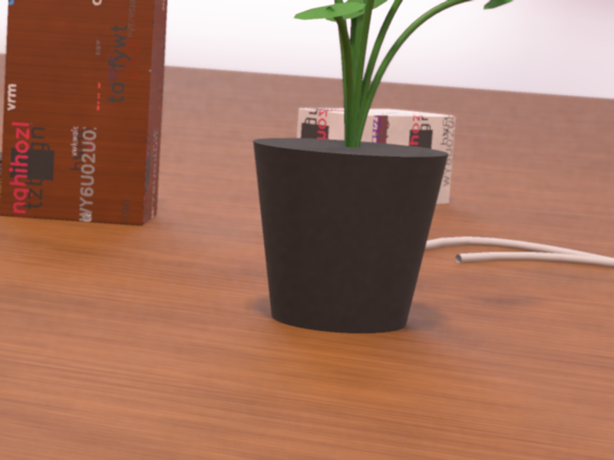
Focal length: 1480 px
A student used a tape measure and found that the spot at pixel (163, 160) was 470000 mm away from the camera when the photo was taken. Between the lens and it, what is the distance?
Roughly 1560 mm. The 470000 mm figure must have the wrong number or unit.
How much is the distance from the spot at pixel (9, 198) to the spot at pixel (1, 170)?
Somewhere around 20 mm.
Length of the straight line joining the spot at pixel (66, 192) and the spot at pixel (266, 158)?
Roughly 364 mm in a straight line.
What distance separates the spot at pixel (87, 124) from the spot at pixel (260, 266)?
208 mm
